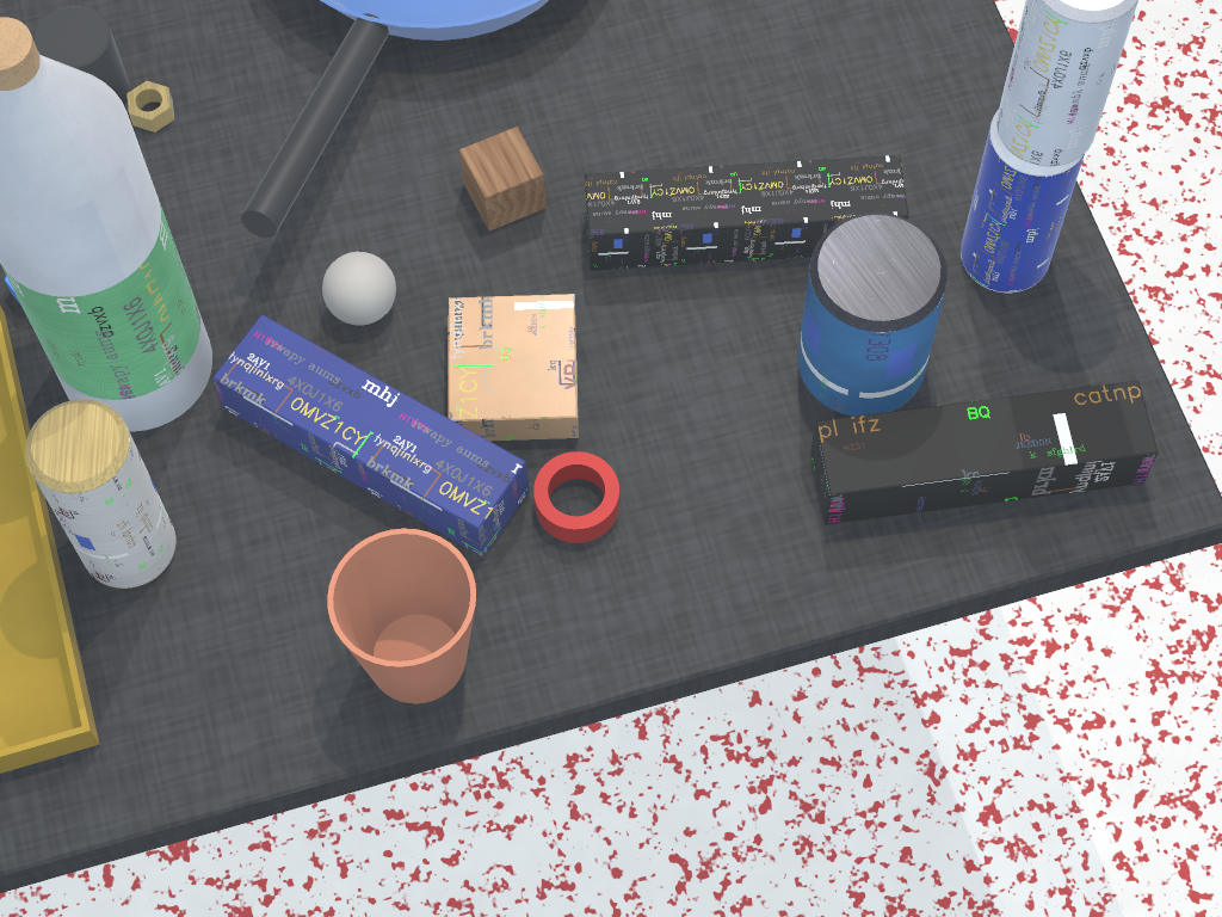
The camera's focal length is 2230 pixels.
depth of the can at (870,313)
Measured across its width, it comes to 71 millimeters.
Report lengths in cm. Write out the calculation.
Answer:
Real span ≈ 7.1 cm (as stated)
Edges: (804, 302), (934, 328)
Apparent span = sqrt((934 - 804)^2 + (328 - 302)^2) = 133 px
Depth = focal length * real span / apparent span = 2230 * 7.1 / 133 = 119.0 cm
